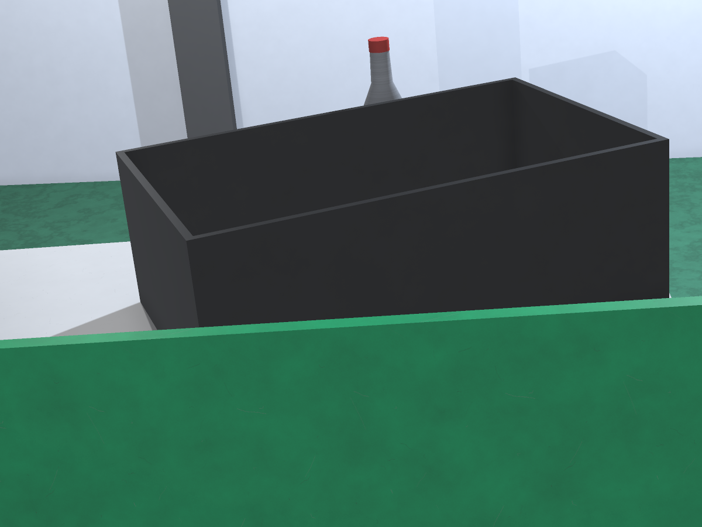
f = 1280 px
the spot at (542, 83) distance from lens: 4.07 metres
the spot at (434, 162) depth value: 1.88 metres
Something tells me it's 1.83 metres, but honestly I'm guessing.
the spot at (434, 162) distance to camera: 1.88 metres
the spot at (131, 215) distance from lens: 1.7 metres
